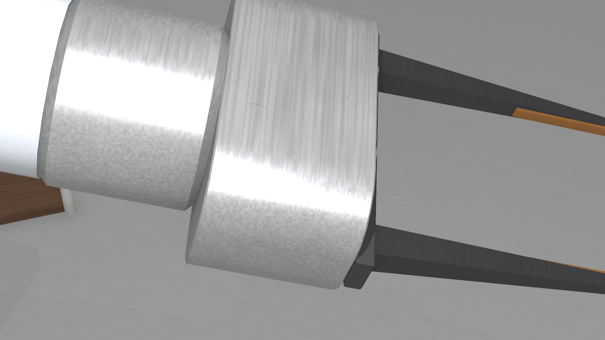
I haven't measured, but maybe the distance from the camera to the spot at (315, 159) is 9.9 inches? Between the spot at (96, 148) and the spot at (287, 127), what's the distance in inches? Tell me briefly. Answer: Roughly 2.2 inches.
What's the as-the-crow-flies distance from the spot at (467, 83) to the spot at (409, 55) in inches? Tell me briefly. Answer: Around 65.4 inches.
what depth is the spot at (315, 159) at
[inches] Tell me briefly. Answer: Close to 11.6 inches.
